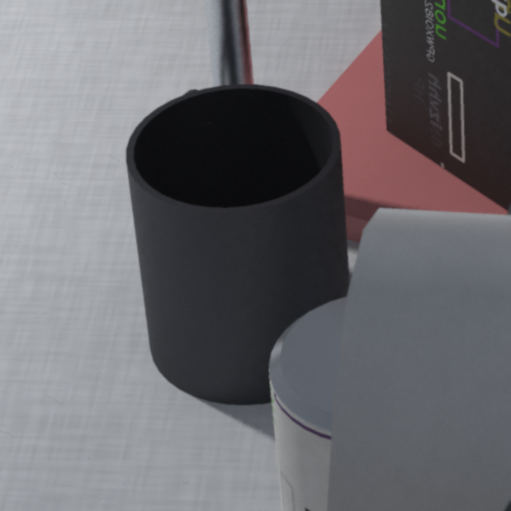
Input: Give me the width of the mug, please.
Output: Roughly 82 mm
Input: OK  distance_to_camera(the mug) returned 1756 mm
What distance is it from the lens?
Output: 1756 mm
